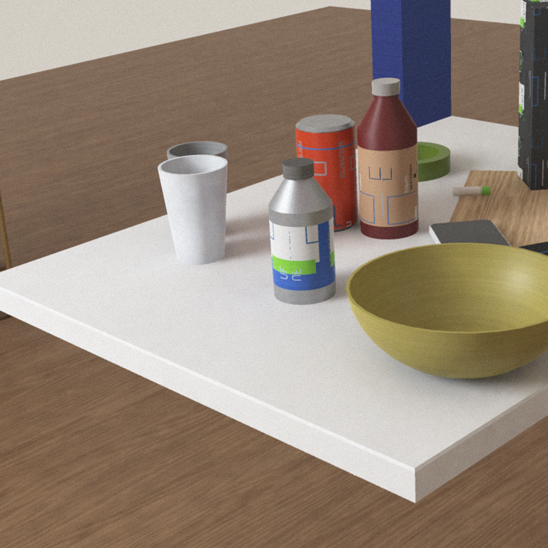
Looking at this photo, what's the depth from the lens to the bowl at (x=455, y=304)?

Roughly 106.4 cm from the viewpoint.

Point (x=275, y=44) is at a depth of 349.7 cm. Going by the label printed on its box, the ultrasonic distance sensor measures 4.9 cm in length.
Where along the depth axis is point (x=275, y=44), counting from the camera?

The camera is 349.7 cm from point (x=275, y=44).

